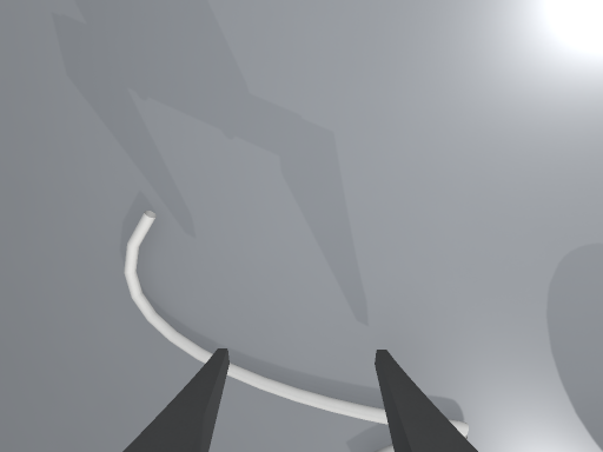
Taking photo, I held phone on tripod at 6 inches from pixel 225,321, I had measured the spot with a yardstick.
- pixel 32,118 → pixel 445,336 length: 9 inches.
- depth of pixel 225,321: 6 inches.
